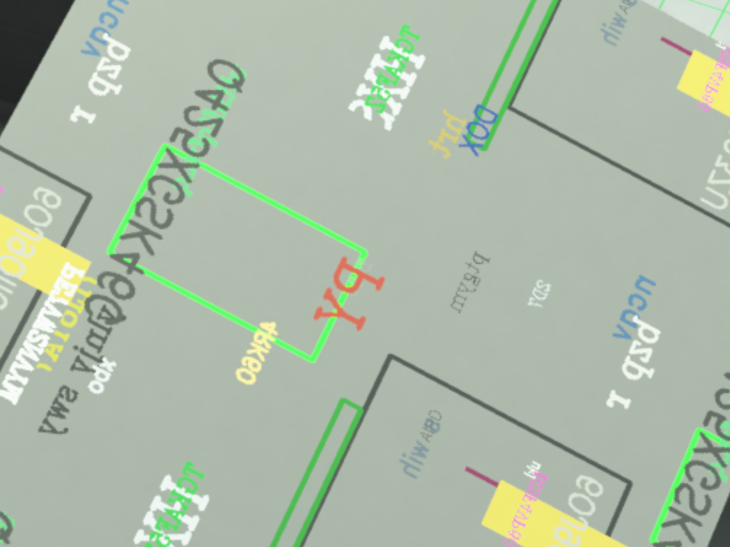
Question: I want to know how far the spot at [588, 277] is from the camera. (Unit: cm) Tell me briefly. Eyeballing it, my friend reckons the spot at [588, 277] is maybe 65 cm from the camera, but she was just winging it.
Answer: It's roughly 128 cm from the lens.

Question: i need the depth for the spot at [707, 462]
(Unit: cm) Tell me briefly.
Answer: 126 cm from the camera.

